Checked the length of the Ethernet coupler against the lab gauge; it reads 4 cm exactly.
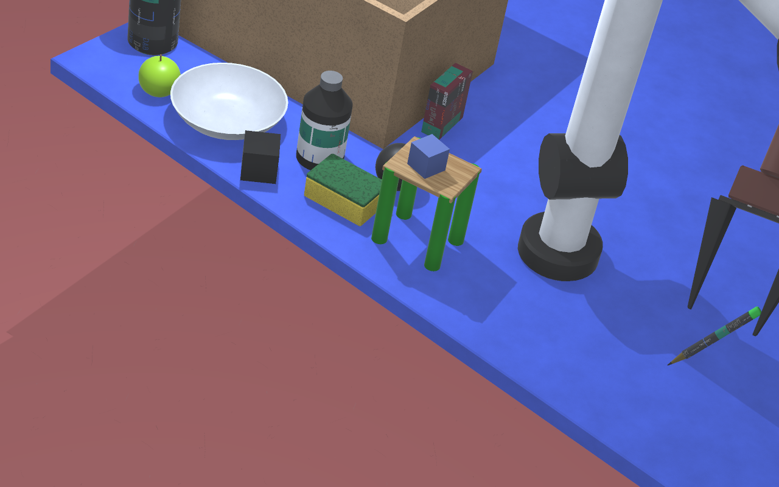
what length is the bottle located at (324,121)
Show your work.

Distance from the camera: about 227.4 cm
Edges: (319, 163), (332, 70)
Apparent span = sqrt((332 - 319)^2 + (163 - 70)^2) = 94 px
Focal length: about 1650 px
Real span = distance from the camera * apparent span / focal length = 227.4 * 94 / 1650 = 13.0 cm
